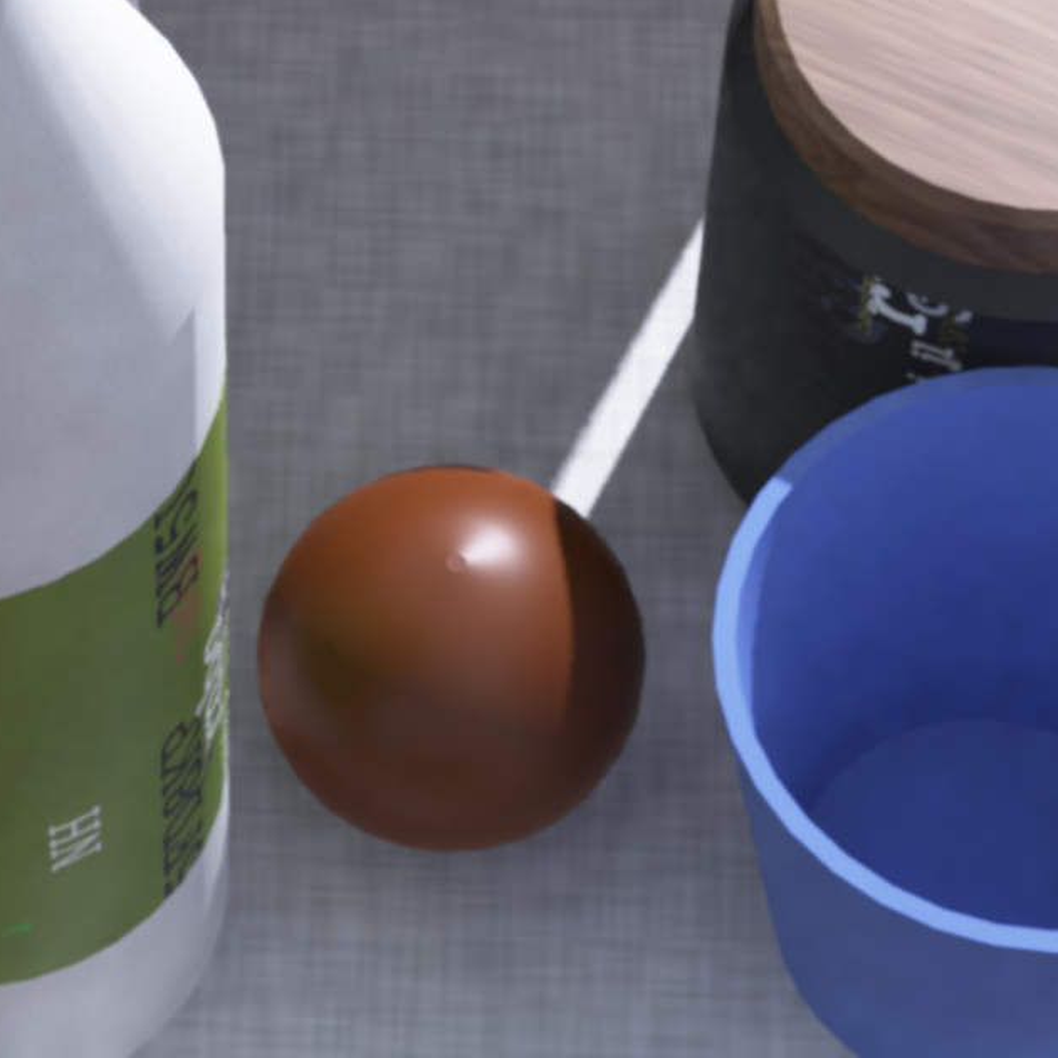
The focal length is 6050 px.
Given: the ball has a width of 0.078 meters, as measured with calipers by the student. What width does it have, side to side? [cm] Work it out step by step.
Actual size ≈ 7.8 cm, as given
So the width is 7.8 cm.
